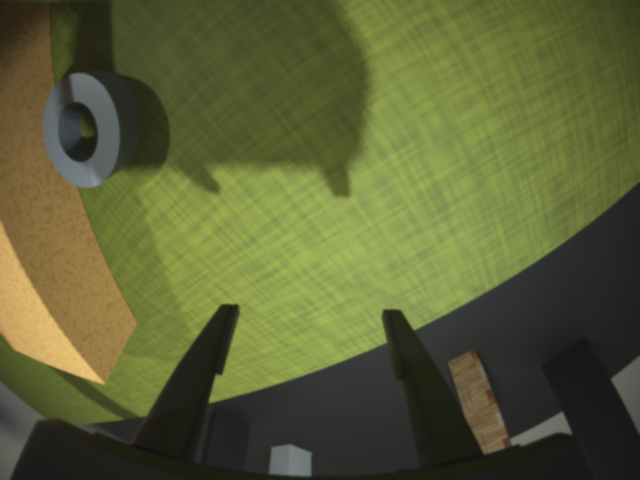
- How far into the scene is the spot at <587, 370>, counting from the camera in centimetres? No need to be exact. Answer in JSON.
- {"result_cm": 125}
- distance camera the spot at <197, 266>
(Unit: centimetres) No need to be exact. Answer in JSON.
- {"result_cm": 17}
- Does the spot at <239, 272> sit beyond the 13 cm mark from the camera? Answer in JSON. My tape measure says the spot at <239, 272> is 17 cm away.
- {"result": true}
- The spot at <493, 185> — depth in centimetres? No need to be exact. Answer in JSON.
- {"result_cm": 14}
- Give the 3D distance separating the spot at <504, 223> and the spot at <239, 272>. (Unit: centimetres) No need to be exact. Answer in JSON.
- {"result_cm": 16}
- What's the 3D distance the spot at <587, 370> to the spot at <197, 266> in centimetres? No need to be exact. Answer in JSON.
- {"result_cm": 243}
